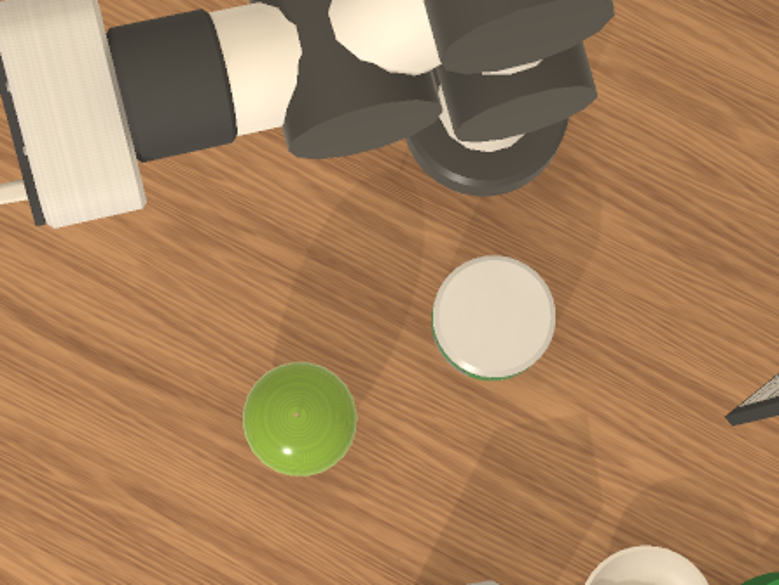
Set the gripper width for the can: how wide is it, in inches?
3.3 inches.

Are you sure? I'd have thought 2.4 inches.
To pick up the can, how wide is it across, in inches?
3.3 inches.

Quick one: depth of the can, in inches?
37.1 inches.

